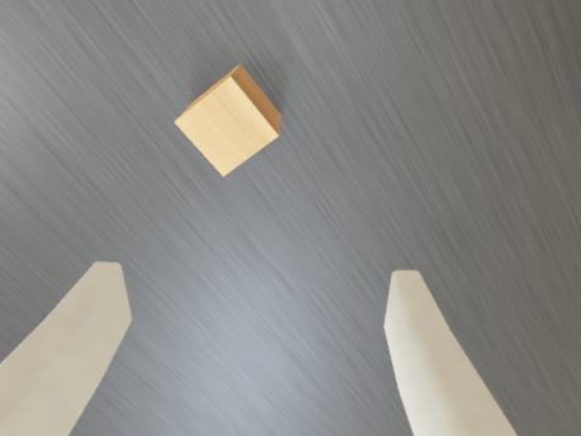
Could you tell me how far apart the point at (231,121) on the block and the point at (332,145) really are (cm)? roughly 7 cm
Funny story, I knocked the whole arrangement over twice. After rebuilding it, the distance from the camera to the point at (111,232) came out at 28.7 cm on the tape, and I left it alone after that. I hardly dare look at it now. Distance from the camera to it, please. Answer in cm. 28.7 cm
